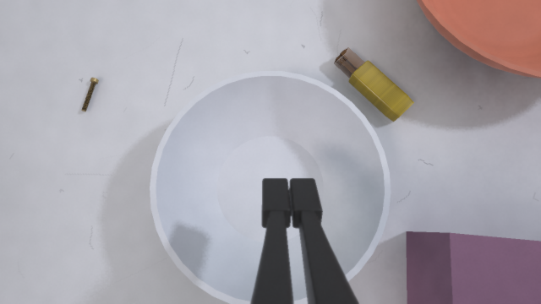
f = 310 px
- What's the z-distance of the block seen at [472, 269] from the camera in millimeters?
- Roughly 133mm.
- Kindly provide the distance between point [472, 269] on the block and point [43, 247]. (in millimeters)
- My estimate is 223mm.
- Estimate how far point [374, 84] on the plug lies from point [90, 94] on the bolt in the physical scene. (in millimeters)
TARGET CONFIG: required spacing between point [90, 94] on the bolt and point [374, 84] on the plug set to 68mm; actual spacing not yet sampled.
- It comes to 179mm.
